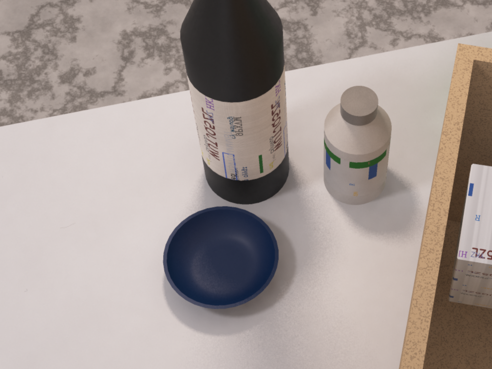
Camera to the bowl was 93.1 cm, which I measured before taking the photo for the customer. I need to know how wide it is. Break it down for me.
Depth: about 93.1 cm, as given
Edges: (163, 257), (278, 257)
Size in pixels = 278 - 163 = 115 px
Focal length: about 990 px
Real size = depth * size in pixels / focal length = 93.1 * 115 / 990 = 10.8 cm
